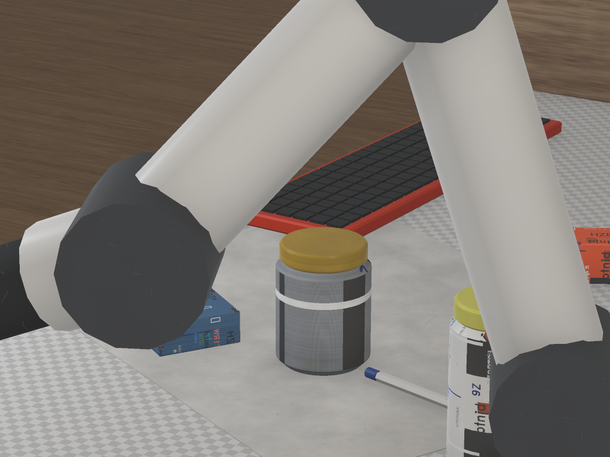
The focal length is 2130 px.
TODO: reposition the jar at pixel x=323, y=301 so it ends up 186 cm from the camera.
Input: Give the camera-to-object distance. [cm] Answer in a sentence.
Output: Measured from the camera, the jar at pixel x=323, y=301 is 165 cm away.
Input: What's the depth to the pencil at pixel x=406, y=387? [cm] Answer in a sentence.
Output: The depth at the pencil at pixel x=406, y=387 is 165 cm.
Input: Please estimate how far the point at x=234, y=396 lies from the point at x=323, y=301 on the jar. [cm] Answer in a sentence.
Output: The Euclidean distance from the point at x=323, y=301 on the jar to the point at x=234, y=396 measures 10 cm.
